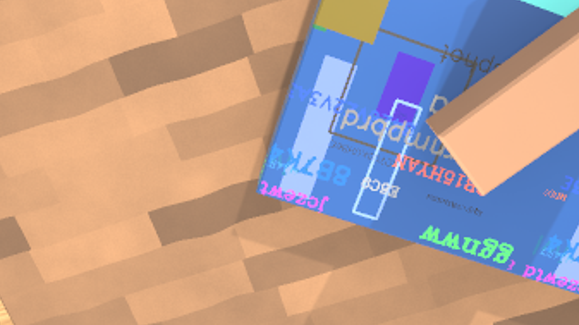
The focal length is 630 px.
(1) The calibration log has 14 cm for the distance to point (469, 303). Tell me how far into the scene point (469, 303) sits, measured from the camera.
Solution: 14 cm.
